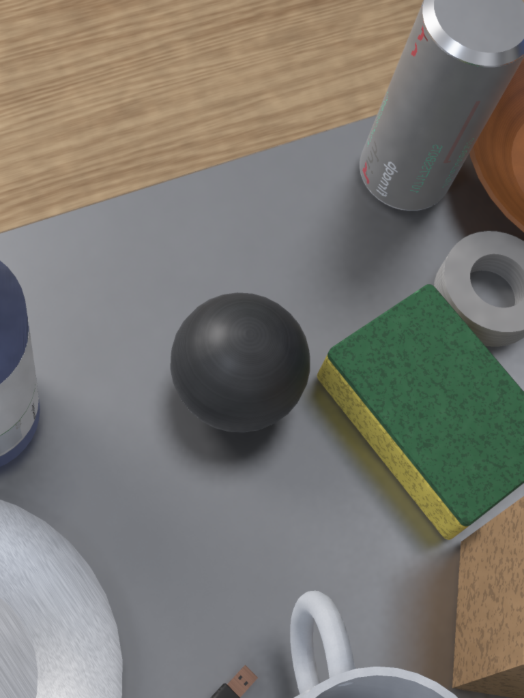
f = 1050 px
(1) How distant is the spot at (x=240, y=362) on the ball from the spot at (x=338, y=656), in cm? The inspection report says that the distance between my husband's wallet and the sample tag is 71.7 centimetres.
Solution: 13.9
